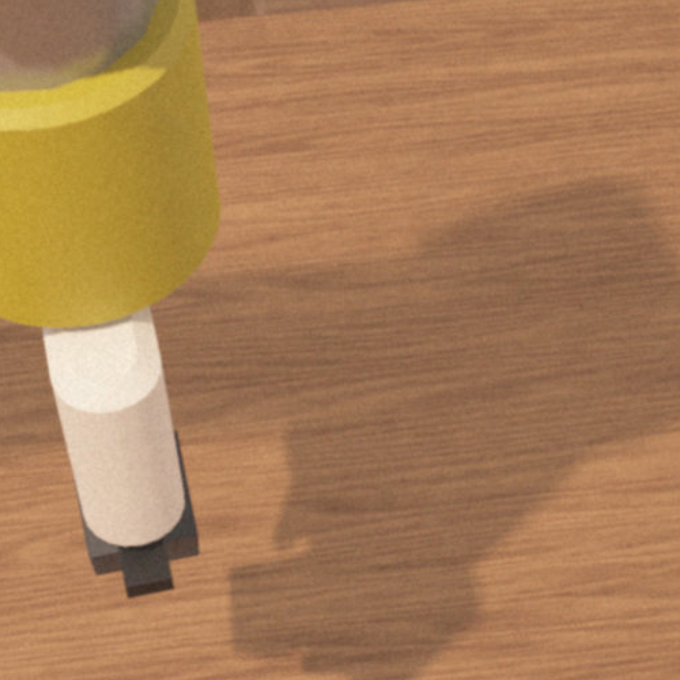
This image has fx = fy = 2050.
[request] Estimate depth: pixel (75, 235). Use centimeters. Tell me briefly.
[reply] It's about 42.7 centimeters away.
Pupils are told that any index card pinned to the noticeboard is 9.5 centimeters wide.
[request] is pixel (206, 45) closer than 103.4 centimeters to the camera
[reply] yes
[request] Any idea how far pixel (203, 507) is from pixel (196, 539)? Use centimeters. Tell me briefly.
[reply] They're about 16.4 centimeters apart.
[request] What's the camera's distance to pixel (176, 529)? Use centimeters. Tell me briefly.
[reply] Maybe 54.3 centimeters.
